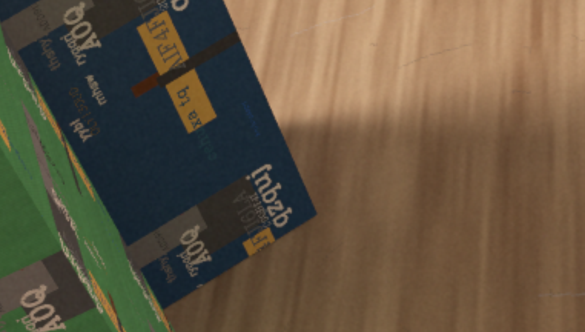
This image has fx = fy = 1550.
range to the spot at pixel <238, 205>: 47.8 centimeters
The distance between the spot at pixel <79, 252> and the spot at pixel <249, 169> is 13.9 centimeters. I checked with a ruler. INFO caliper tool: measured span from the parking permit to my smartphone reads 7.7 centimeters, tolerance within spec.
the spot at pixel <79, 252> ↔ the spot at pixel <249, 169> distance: 13.9 centimeters
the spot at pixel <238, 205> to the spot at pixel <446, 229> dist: 6.4 centimeters
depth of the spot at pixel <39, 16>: 41.8 centimeters
